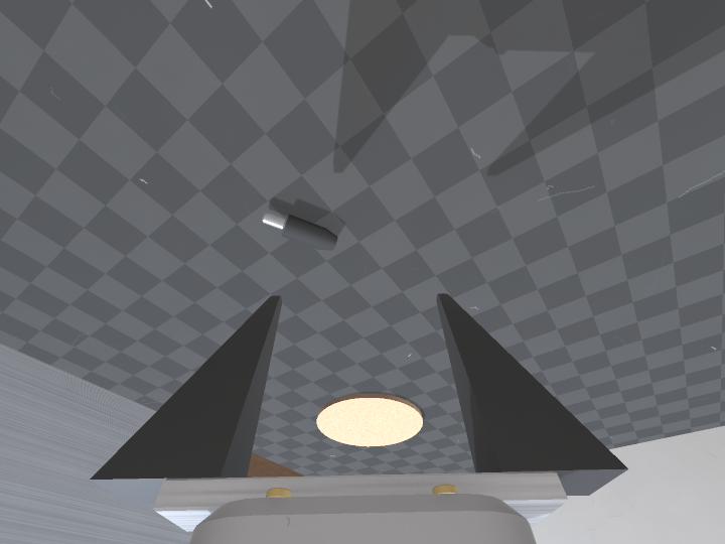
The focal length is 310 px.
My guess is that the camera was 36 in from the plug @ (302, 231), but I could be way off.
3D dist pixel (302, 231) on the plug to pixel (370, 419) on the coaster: 8 in
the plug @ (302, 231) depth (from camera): 6 in
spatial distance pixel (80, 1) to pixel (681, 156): 9 in
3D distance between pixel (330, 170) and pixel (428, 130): 2 in
